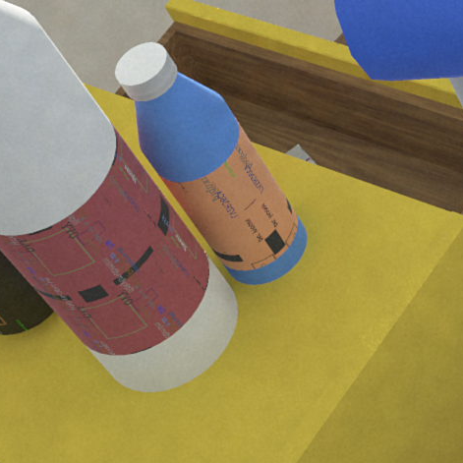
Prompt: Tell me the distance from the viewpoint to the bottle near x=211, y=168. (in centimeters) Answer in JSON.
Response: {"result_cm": 92}

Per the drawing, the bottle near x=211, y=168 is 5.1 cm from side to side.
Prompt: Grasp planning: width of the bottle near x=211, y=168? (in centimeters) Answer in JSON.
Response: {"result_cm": 5.1}

